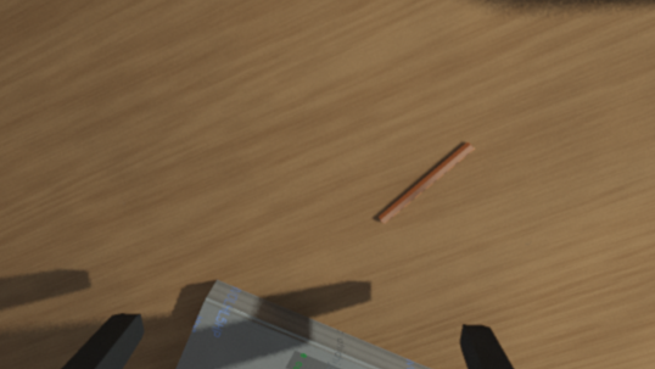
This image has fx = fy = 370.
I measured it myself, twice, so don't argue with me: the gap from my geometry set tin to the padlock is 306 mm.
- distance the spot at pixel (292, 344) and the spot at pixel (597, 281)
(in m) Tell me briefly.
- Between the spot at pixel (292, 344) and the spot at pixel (597, 281), the distance is 0.105 m.
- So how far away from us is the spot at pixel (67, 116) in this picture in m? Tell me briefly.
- The camera sees the spot at pixel (67, 116) at a depth of 0.119 m.
